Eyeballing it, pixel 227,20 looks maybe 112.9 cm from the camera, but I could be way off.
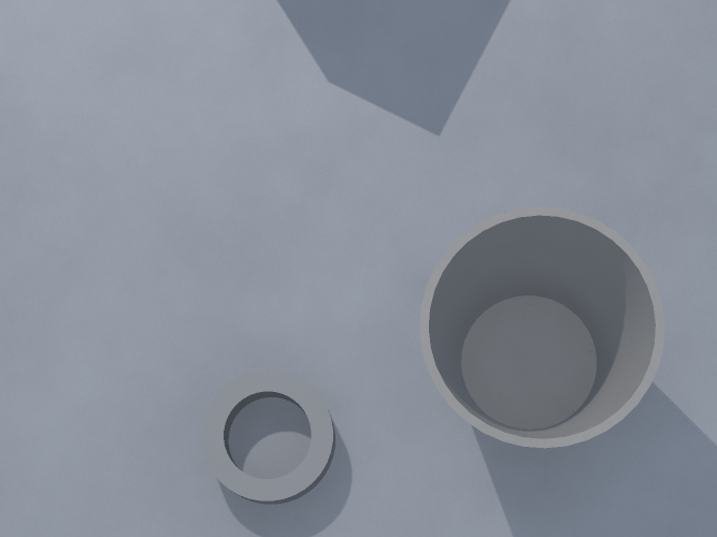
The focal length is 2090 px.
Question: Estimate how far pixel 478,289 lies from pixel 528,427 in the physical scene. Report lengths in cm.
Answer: 5.9 centimeters

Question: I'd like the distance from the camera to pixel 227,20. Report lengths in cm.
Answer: 80.6 centimeters

